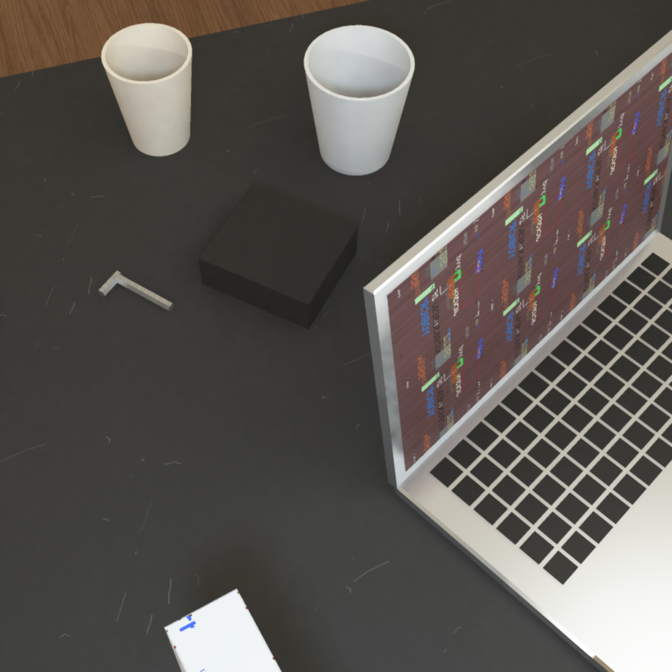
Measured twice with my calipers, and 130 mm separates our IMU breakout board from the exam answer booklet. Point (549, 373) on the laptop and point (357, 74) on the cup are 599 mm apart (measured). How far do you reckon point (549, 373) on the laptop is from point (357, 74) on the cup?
599 mm
